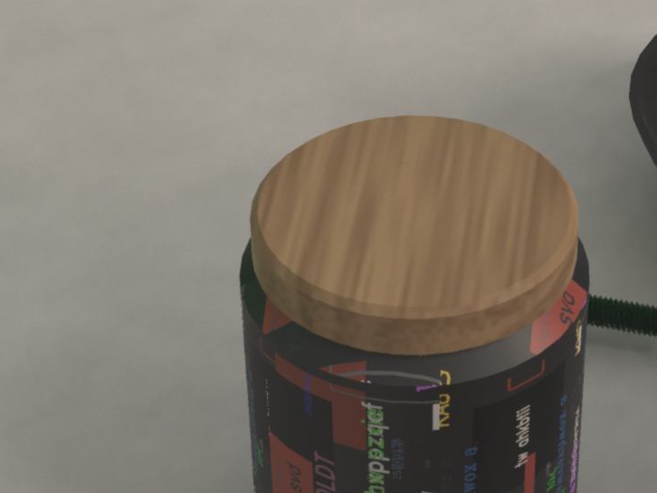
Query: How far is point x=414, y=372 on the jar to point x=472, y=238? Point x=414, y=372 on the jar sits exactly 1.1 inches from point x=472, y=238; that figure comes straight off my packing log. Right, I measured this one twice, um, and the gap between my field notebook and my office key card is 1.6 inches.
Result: 1.1 inches
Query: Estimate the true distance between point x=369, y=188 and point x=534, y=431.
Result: 2.2 inches
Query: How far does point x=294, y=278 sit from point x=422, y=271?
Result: 0.9 inches
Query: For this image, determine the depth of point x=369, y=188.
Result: 16.7 inches
